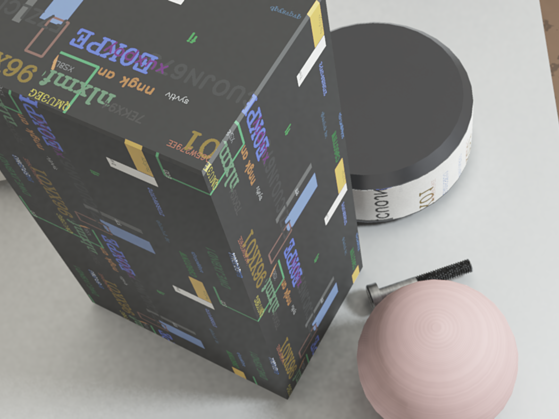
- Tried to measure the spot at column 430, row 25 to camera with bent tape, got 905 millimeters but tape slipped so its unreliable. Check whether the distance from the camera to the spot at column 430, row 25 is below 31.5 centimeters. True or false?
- False
